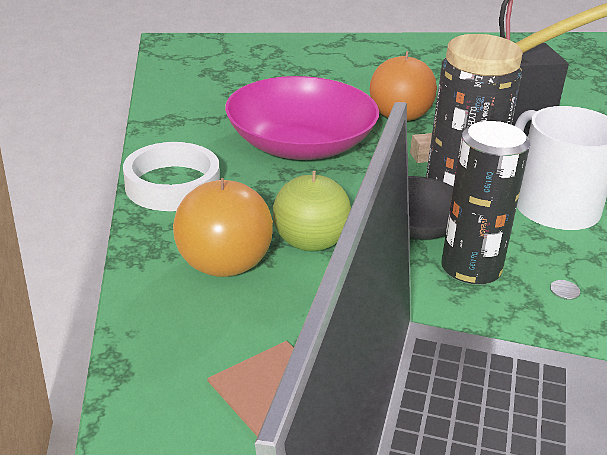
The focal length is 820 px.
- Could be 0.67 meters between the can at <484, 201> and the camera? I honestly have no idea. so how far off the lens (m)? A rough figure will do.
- 0.65 meters
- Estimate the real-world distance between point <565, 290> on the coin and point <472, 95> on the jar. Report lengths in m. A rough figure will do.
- 0.19 meters
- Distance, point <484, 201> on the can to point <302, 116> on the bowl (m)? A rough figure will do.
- 0.34 meters
